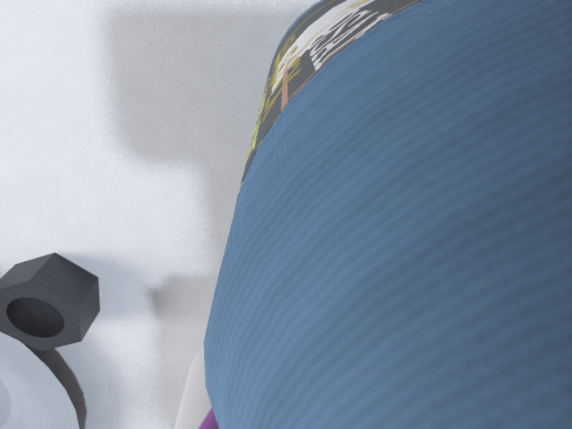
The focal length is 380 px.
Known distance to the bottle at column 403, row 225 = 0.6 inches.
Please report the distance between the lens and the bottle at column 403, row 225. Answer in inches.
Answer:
0.6
